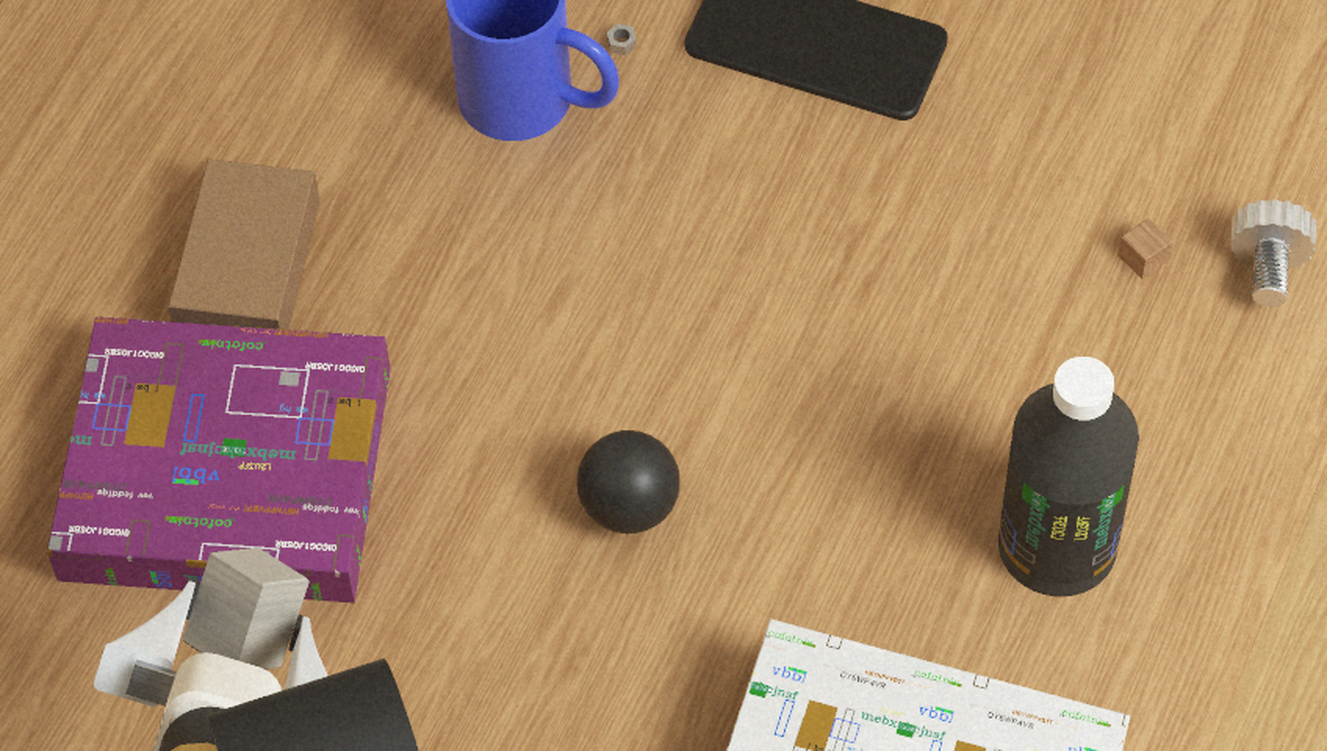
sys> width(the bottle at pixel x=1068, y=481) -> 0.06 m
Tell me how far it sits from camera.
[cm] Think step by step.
Physical size = 6.0 cm, as given
Endpoints: (1007, 464), (1129, 487)
Size in pixels = √((1129 − 1007)² + (487 − 464)²) = 124 px
Focal length ≈ 3520 px
Depth = focal length × physical size ÷ size in pixels = 3520 × 6.0 ÷ 124 = 170.3 cm
